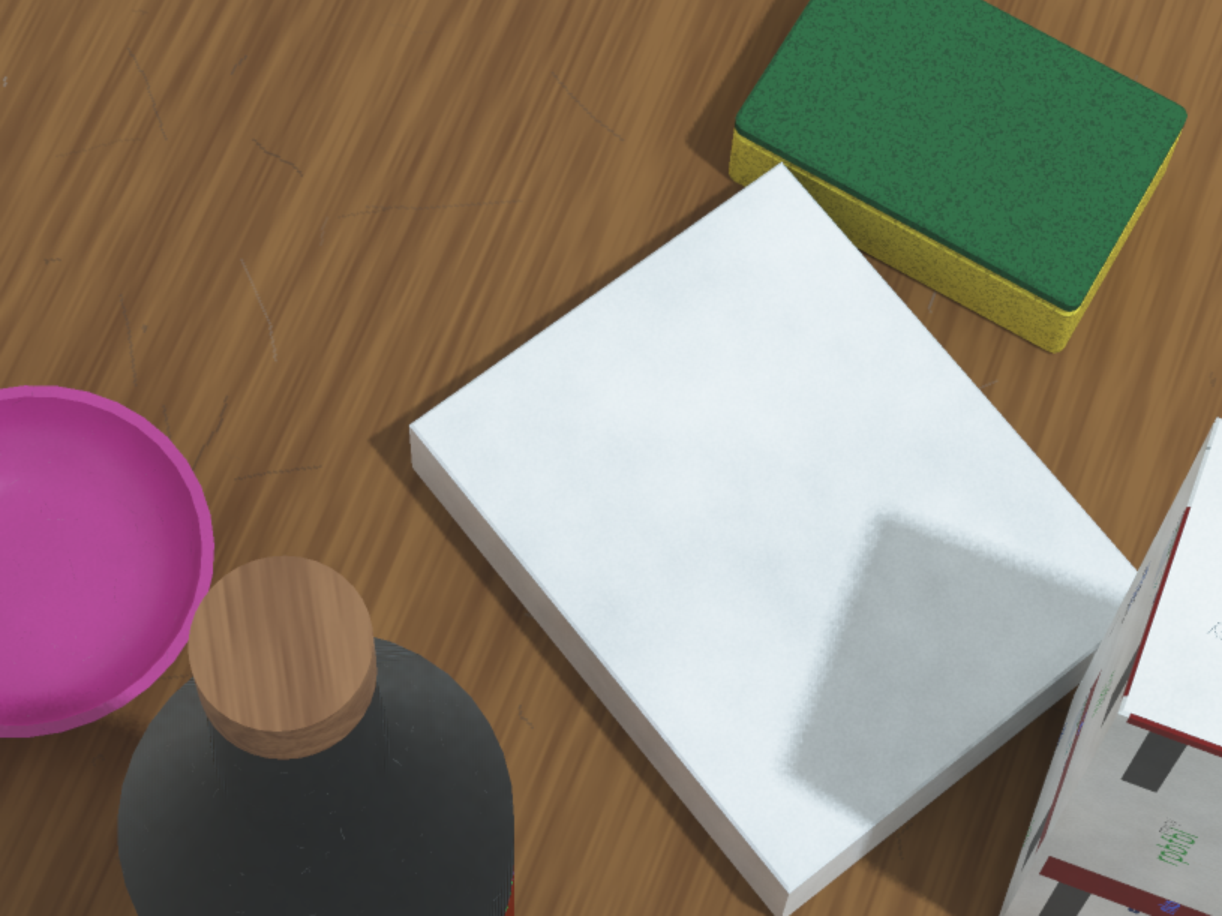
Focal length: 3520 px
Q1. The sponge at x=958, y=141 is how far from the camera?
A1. Around 92 cm

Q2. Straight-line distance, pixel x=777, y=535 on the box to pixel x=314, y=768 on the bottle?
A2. Around 29 cm

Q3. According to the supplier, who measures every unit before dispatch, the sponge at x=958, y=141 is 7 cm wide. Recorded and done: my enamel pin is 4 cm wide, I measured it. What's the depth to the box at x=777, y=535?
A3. Around 84 cm

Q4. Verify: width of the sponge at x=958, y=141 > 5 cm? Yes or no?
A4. Yes

